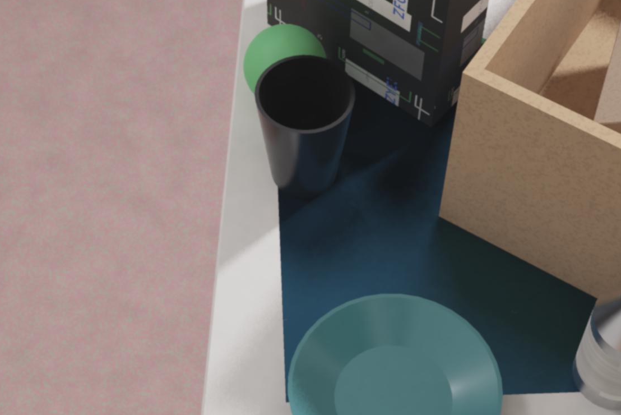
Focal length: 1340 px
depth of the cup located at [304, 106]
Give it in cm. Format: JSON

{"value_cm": 102.4}

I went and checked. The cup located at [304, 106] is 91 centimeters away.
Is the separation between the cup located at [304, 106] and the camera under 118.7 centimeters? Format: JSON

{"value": true}

